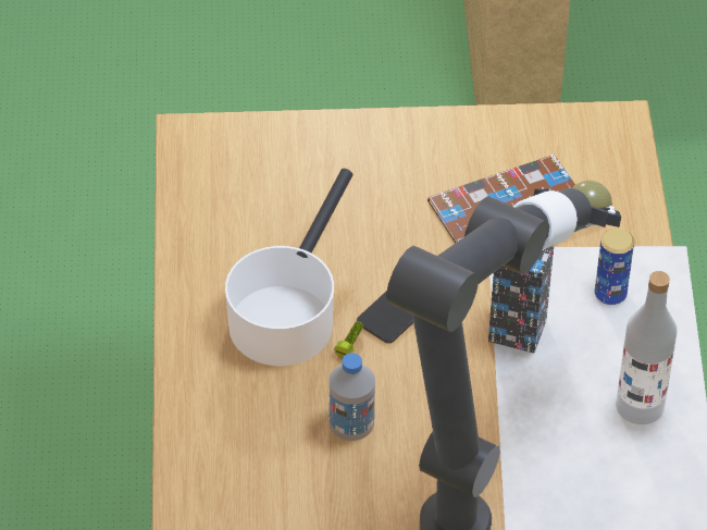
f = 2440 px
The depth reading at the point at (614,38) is 5.5 m.
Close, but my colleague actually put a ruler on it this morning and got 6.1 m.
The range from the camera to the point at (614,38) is 6.1 m.
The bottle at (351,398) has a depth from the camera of 4 m.
